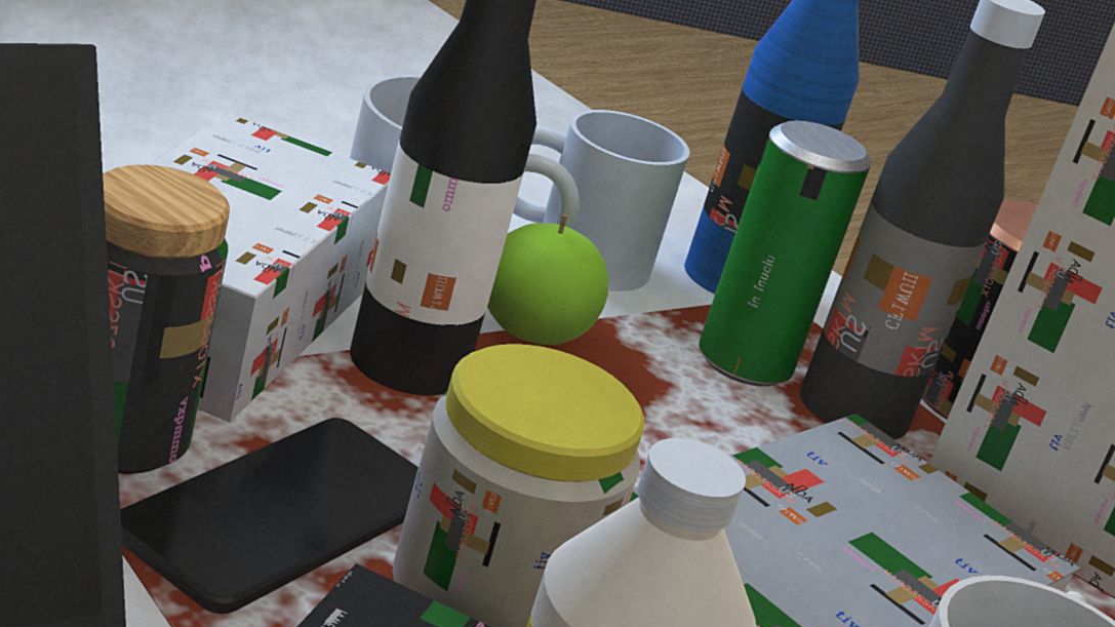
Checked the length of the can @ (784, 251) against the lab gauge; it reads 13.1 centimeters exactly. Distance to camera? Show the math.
True size ~ 13.1 cm (given)
Opposite edges: (740, 382), (827, 127)
Apparent size = sqrt((827 - 740)**2 + (382 - 127)**2) = 269 px
Focal length ~ 1810 px
Depth = focal length * true size / apparent size = 1810 * 13.1 / 269 = 88.1 cm
